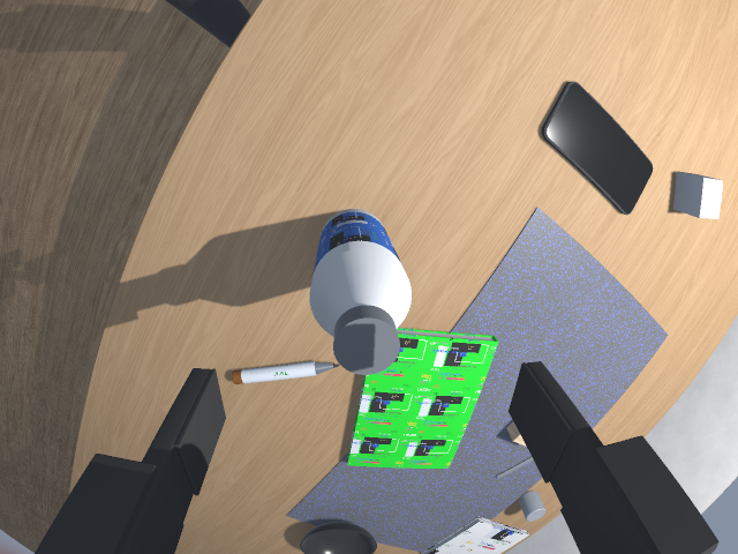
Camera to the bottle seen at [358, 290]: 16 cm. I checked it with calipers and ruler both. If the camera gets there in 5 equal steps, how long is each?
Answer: Going by the figure you gave, it's 3.2 cm.
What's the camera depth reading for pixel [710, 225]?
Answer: 30.5 cm.
